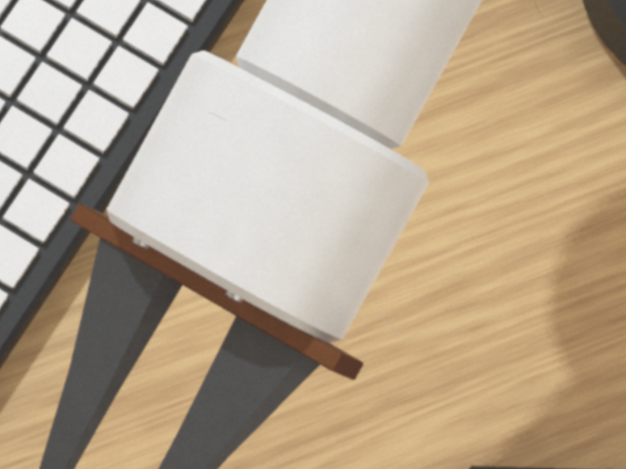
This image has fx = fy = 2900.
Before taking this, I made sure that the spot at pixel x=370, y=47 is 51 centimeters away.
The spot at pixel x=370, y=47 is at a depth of 51 centimeters.
